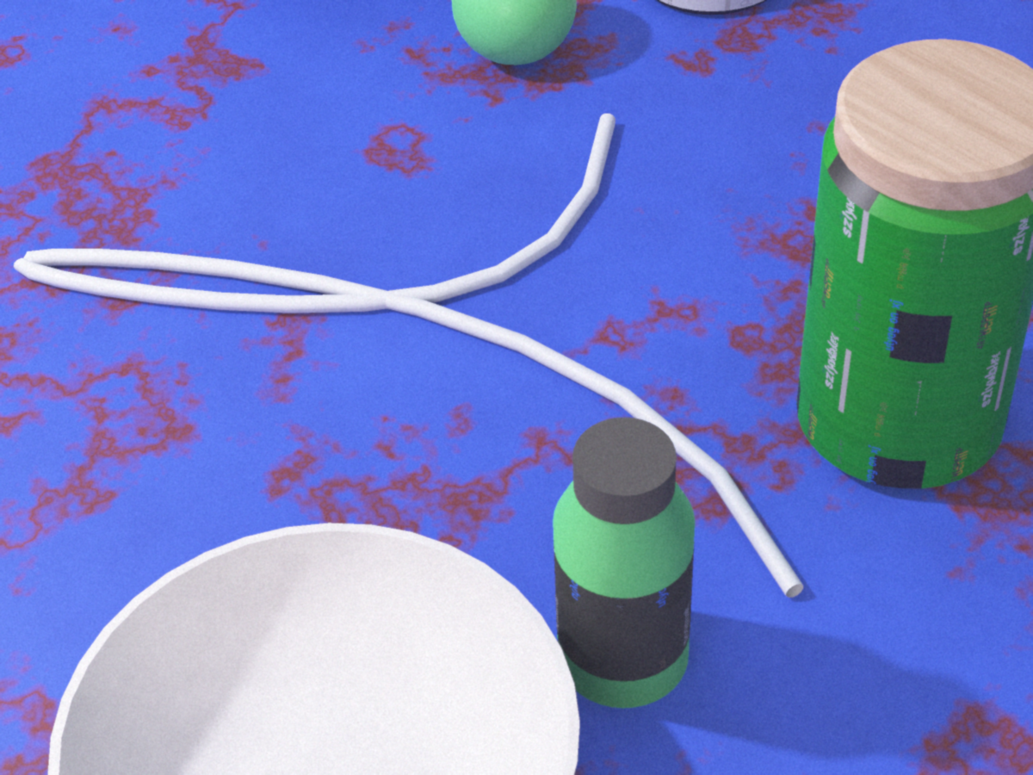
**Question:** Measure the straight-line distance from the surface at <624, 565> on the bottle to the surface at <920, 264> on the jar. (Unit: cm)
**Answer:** roughly 13 centimetres

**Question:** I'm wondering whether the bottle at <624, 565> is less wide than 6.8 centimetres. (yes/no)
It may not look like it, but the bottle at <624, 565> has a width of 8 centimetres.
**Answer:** no

